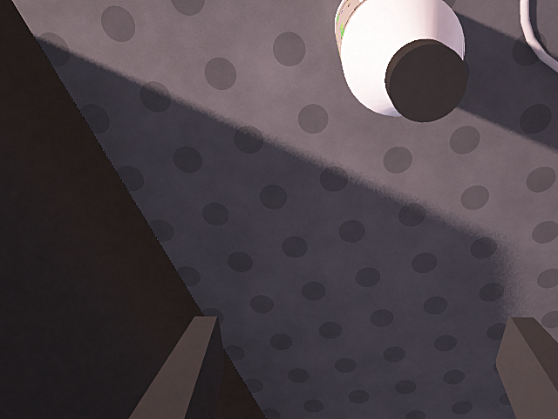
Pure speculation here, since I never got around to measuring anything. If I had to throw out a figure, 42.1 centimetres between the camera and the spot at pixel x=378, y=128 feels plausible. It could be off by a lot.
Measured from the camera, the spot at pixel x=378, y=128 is 36.6 centimetres away.
